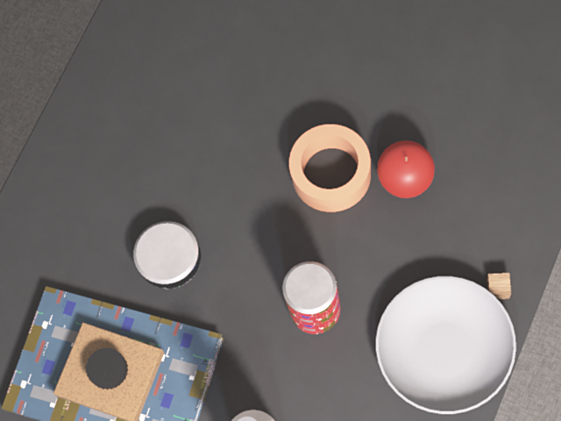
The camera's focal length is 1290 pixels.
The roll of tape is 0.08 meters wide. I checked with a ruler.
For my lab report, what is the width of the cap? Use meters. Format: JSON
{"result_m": 0.04}
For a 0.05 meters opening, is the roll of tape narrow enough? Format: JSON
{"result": false}
